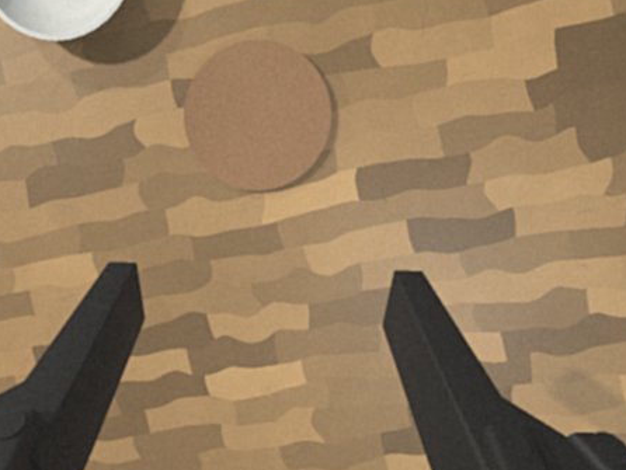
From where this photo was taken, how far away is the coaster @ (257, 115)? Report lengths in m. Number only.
0.253
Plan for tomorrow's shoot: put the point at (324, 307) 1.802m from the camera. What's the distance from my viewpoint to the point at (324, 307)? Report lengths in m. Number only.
0.281
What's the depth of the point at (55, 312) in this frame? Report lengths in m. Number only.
0.274
